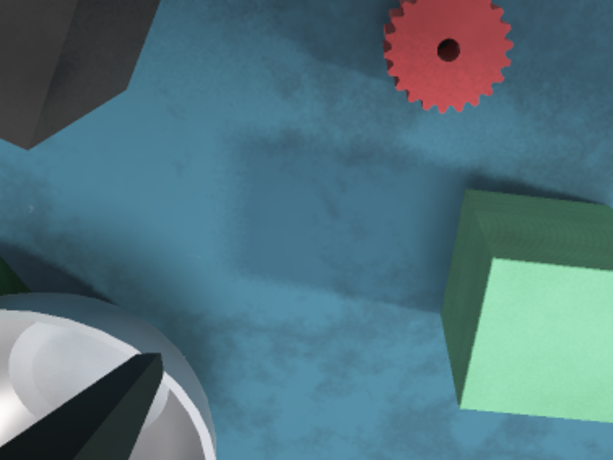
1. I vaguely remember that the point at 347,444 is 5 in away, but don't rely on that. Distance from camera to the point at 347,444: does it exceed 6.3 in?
Yes.
